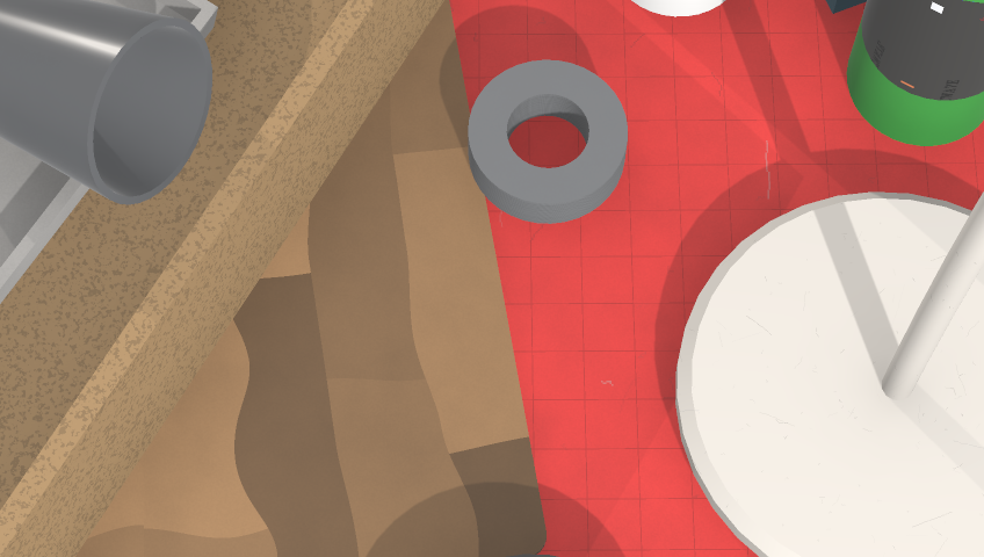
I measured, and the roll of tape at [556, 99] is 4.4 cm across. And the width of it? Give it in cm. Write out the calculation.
Actual size ≈ 4.4 cm, as given
So the width is 4.4 cm.
